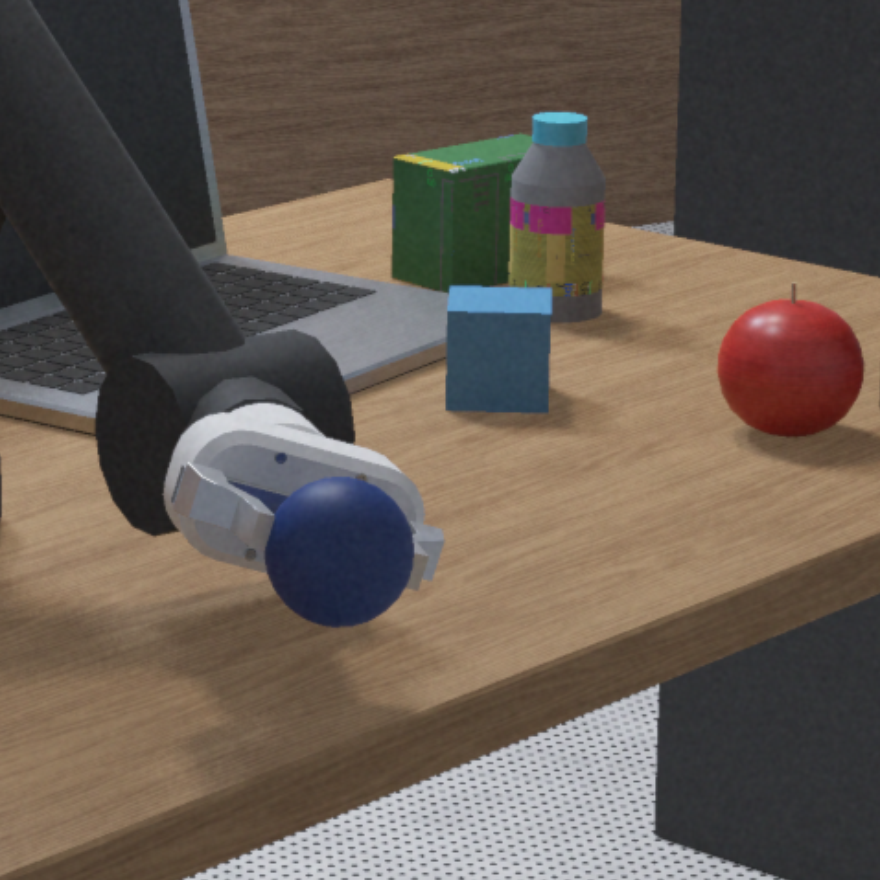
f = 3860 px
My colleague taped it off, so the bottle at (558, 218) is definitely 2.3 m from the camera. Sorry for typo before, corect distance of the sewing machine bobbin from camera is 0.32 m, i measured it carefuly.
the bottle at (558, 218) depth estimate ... 2.3 m.
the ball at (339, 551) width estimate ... 0.06 m.
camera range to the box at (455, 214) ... 2.37 m.
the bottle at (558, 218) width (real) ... 0.05 m.
